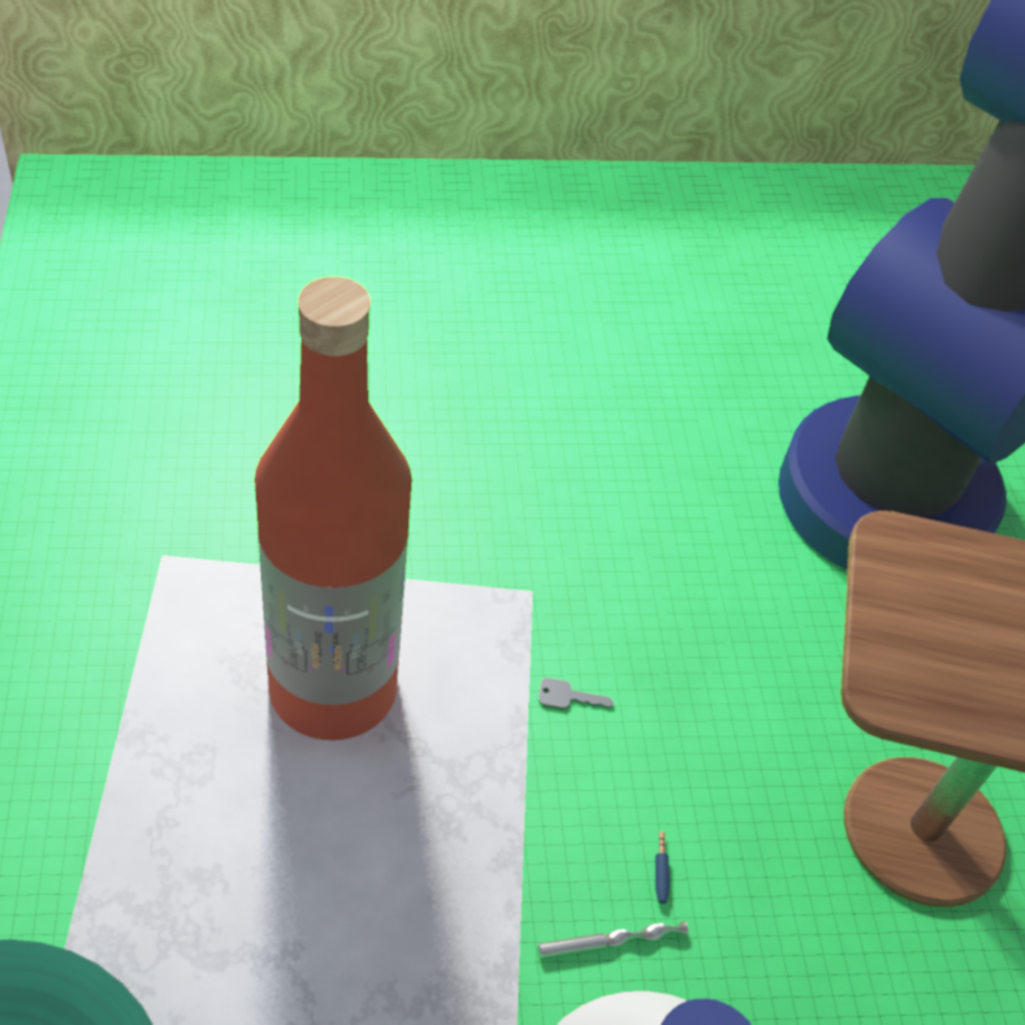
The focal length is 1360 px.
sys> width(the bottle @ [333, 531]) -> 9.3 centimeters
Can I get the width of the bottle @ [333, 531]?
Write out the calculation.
Physical size = 9.3 cm (as stated)
There's nothing to calculate: the width is 9.3 cm.
